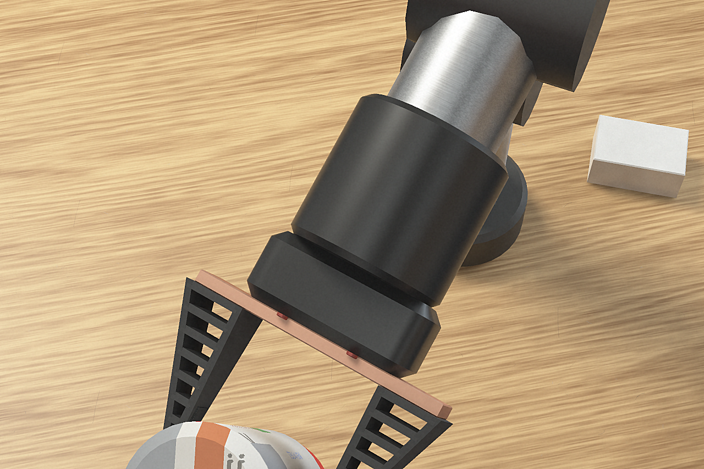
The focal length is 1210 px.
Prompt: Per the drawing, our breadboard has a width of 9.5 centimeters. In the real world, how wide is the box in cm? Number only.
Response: 6.5

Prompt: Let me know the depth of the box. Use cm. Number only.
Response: 83.5

